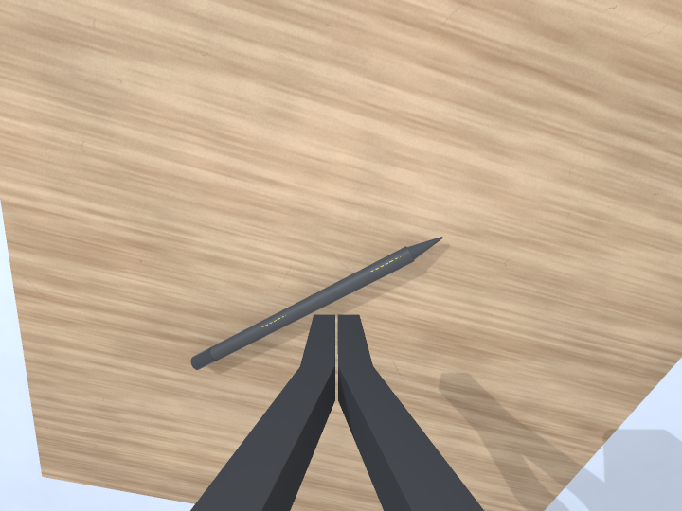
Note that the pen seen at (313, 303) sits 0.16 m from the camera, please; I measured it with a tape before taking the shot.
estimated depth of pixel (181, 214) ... 0.151 m
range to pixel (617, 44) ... 0.122 m
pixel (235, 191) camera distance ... 0.146 m
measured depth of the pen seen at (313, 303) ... 0.16 m
